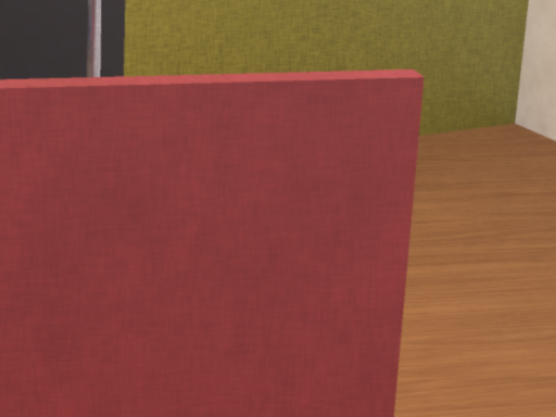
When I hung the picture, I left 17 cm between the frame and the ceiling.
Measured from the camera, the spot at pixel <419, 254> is 391.4 cm away.
